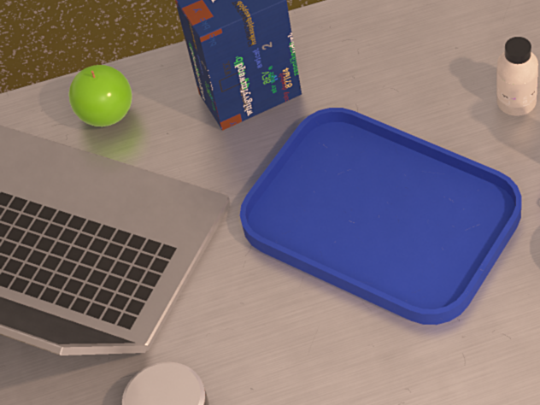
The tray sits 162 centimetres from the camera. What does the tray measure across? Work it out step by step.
Distance from the camera ≈ 162.0 cm (from the question)
Endpoints: (271, 161), (494, 264)
Size in pixels = √((494 - 271)² + (264 - 161)²) = 246 px
Focal length ≈ 1470 px
Actual size = distance from the camera · size in pixels / focal length = 162.0 · 246 / 1470 = 27.1 cm
